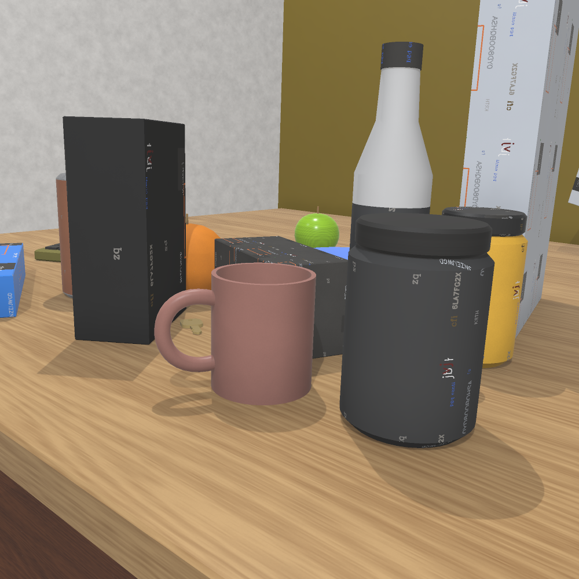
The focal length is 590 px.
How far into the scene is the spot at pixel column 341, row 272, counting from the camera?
Approximately 17.5 in

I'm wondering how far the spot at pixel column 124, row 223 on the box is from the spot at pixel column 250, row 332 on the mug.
Approximately 6.1 in

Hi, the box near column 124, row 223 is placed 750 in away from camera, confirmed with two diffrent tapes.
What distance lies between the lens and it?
That 750 in doesn't fit this picture. I'd estimate 17.6 in.

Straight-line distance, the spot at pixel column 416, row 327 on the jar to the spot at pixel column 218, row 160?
Approximately 163.2 in

